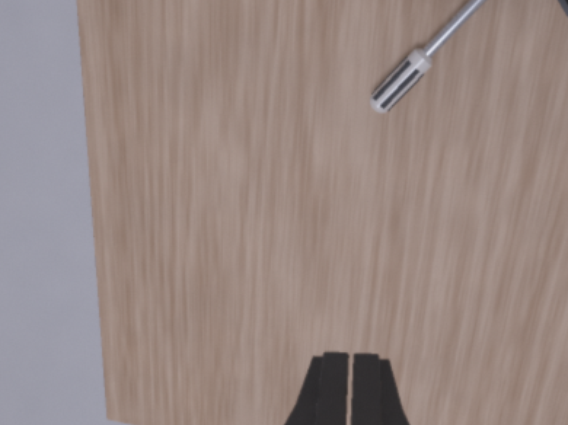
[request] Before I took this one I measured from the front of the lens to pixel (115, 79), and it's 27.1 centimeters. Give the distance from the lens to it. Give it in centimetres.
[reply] 27.1 centimeters.
